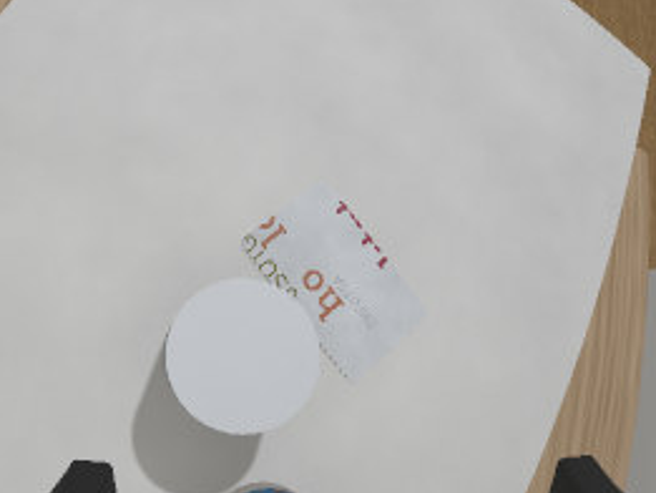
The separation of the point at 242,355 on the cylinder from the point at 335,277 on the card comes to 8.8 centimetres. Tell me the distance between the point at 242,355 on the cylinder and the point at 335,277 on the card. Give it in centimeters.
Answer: 8.8 centimetres
